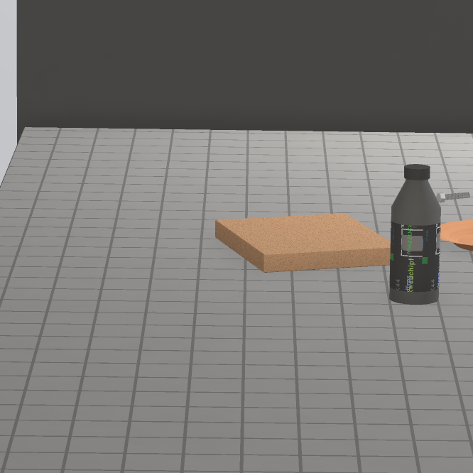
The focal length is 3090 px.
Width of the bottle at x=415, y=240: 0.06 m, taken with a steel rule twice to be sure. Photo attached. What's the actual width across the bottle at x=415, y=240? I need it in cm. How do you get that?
Real size ≈ 6.0 cm, as given
So the width is 6.0 cm.
